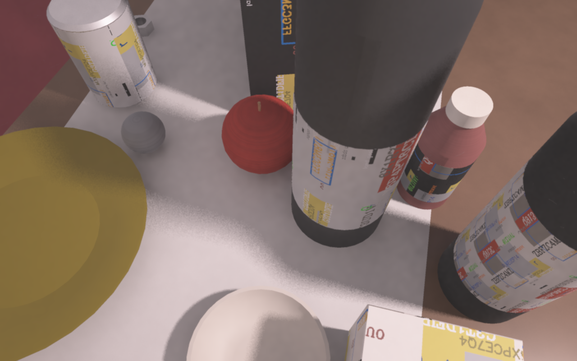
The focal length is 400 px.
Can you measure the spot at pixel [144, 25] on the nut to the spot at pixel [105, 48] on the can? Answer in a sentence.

The distance from the spot at pixel [144, 25] on the nut to the spot at pixel [105, 48] on the can is 144 millimetres.

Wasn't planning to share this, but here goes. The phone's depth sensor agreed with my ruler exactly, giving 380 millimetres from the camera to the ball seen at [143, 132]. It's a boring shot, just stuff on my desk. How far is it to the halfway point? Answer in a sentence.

It works out to 190 millimetres.

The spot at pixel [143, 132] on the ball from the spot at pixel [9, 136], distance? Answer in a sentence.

A string stretched from the spot at pixel [143, 132] on the ball to the spot at pixel [9, 136] would measure 142 millimetres.

